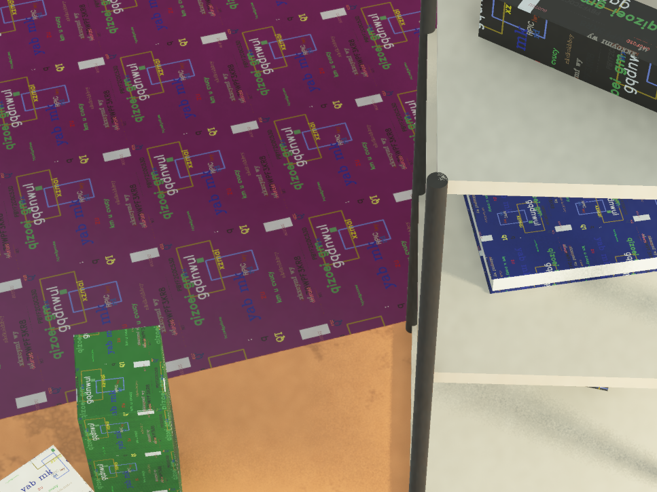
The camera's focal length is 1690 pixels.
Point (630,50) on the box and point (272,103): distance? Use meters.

1.767 m

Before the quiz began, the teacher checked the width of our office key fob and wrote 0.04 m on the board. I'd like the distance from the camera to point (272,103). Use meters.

2.693 m

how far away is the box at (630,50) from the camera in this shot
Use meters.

0.949 m

